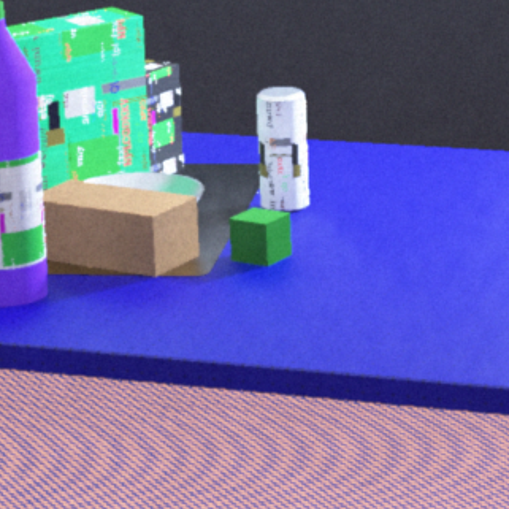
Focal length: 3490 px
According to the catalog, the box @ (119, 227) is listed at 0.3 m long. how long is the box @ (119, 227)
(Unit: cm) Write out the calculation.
Real size: about 30.0 cm (given)
There's nothing to calculate: the length is 30.0 cm.
